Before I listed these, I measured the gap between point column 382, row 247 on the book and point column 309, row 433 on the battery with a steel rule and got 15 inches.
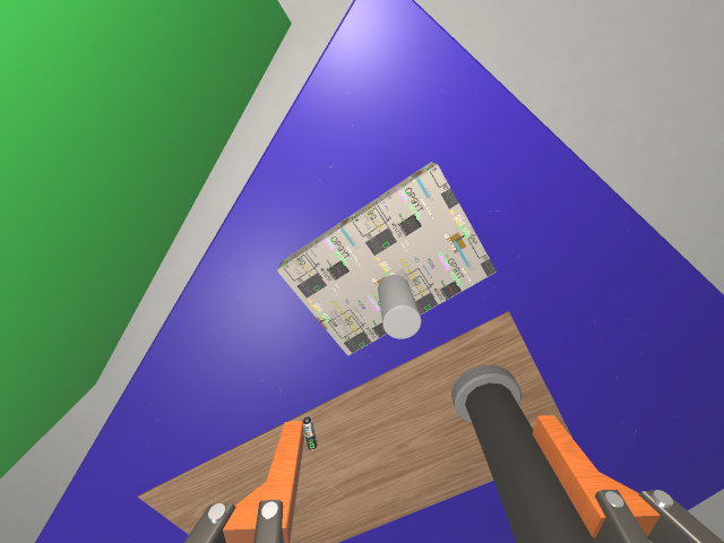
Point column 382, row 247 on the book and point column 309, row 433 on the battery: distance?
15 inches
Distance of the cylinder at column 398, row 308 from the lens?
16 inches
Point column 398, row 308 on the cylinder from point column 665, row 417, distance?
25 inches
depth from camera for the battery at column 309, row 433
24 inches
